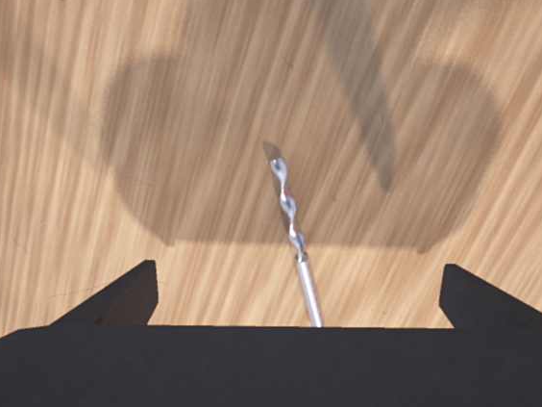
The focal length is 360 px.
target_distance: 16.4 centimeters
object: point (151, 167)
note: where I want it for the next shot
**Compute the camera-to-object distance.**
15.7 centimeters.

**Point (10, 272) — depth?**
17.3 centimeters.

